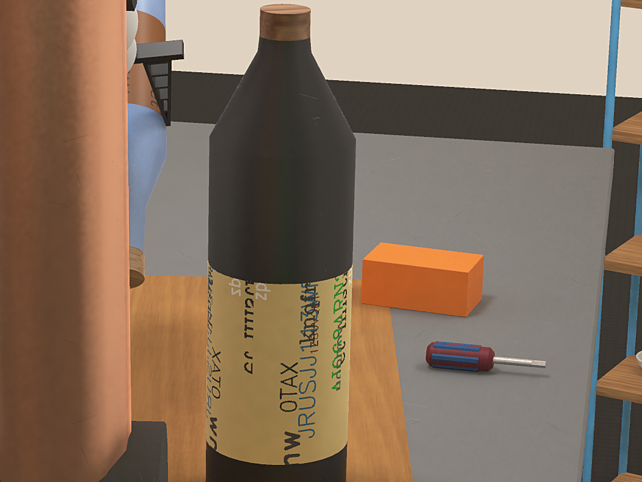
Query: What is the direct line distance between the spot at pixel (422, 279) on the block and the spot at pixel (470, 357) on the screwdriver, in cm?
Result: About 13.9 centimetres.
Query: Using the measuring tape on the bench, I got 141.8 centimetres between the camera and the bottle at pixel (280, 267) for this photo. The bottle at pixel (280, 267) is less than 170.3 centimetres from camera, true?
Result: Yes.
